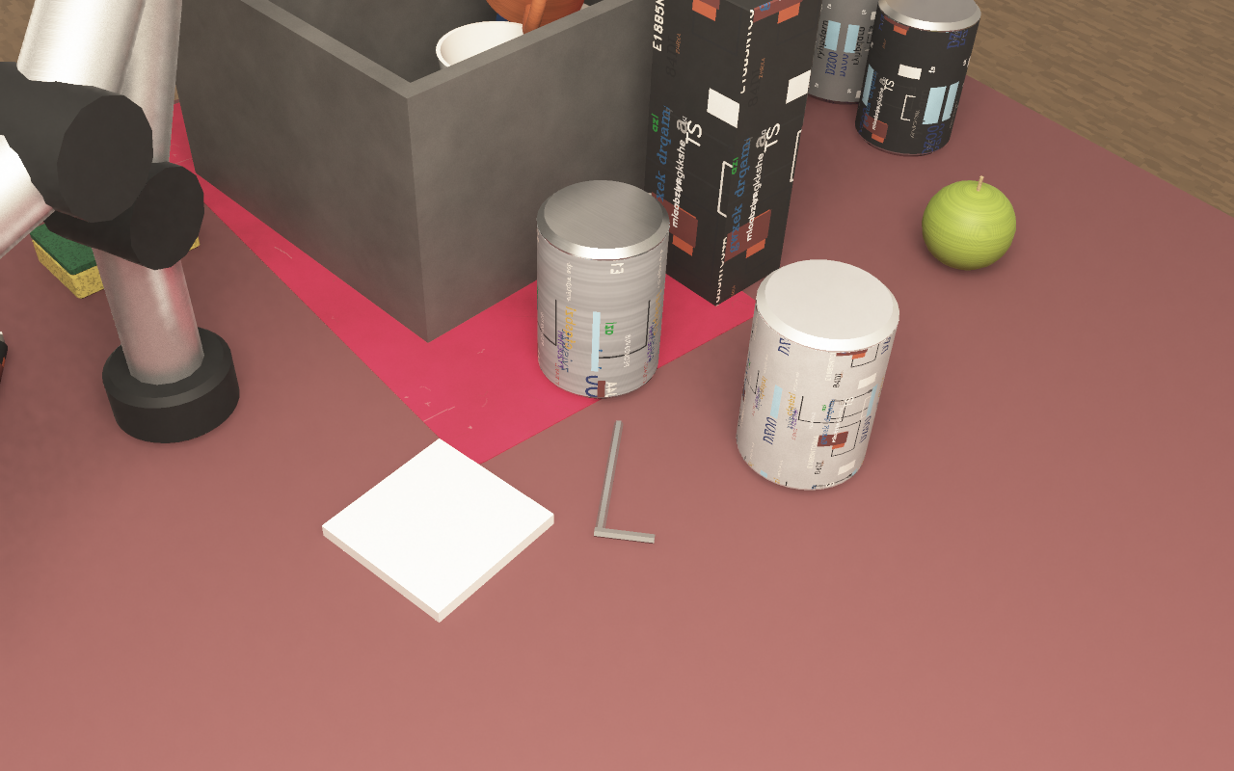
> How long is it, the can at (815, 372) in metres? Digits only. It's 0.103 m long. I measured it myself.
0.103
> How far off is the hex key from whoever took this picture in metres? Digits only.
0.557
